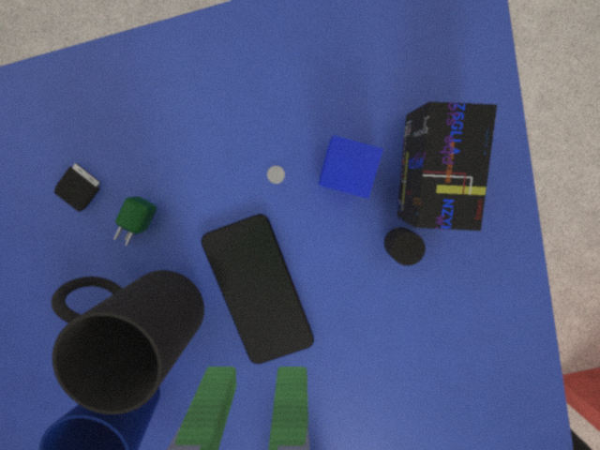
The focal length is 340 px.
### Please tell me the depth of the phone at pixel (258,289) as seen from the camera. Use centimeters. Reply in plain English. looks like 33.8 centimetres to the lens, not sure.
Approximately 36.7 centimetres.

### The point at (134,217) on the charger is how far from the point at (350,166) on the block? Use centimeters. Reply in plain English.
My estimate is 21.7 centimetres.

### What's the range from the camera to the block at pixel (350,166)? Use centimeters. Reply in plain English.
The camera is 30.7 centimetres from the block at pixel (350,166).

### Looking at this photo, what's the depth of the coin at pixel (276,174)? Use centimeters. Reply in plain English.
The depth is 35.4 centimetres.

